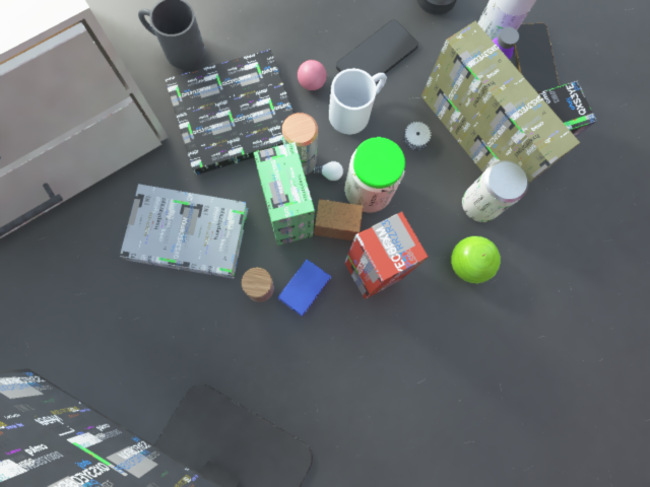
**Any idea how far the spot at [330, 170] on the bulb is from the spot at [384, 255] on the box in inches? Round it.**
I get 10 inches.

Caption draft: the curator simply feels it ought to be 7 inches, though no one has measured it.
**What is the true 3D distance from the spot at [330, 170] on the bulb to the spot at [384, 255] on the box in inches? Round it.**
Roughly 10 inches in a straight line.

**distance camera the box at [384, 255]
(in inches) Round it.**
Estimated at 26 inches.

